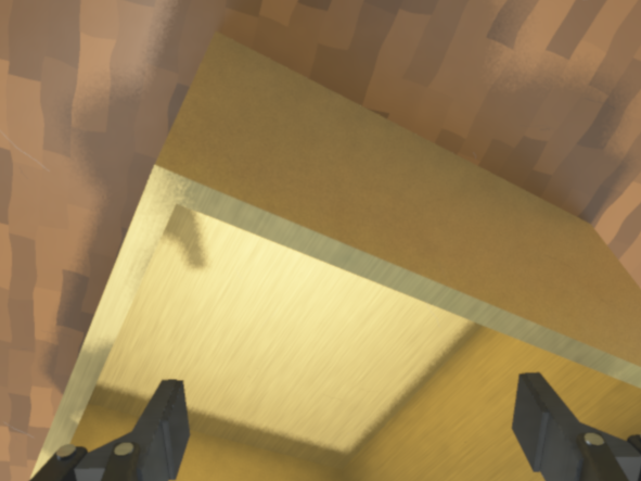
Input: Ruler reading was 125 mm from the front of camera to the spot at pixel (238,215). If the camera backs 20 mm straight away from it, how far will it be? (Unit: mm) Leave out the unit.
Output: 145
